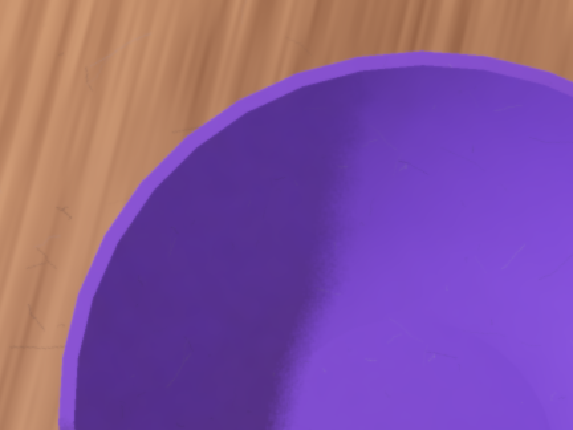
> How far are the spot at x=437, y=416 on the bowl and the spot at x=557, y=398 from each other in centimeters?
2.6
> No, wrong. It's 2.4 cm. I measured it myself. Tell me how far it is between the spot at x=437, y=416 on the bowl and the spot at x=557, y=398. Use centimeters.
2.4
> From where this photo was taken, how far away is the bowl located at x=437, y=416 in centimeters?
63.9
